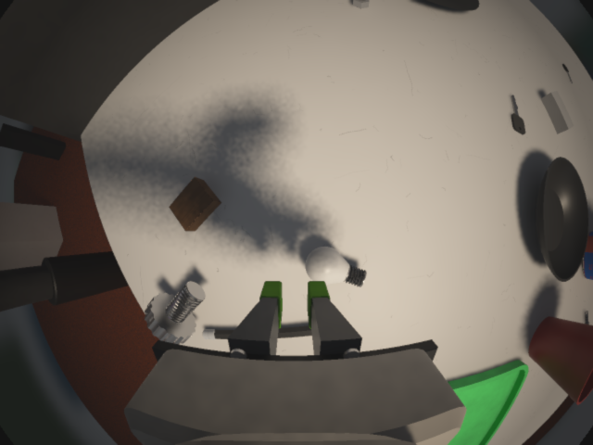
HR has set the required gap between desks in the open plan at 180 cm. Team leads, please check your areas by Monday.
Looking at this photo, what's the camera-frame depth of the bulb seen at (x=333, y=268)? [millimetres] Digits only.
147

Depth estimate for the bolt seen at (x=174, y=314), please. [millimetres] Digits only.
156

